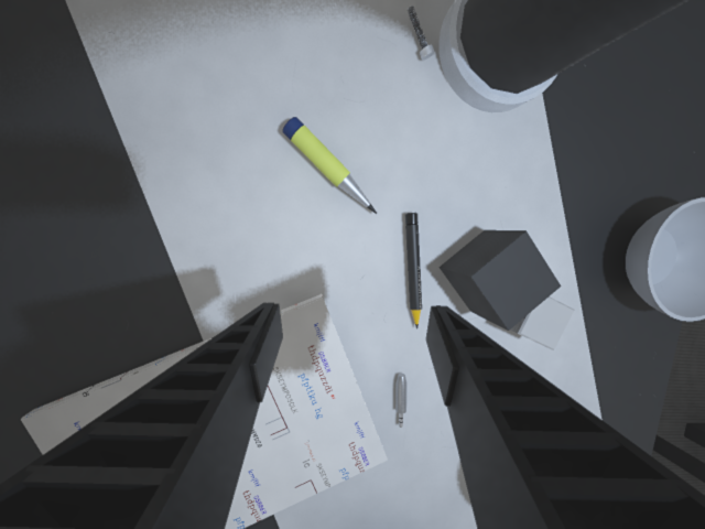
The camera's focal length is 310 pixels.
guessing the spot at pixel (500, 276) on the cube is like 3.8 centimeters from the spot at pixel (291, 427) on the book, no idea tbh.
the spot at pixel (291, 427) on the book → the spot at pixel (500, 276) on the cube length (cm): 18.4
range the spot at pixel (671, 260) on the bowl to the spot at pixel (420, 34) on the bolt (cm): 29.2
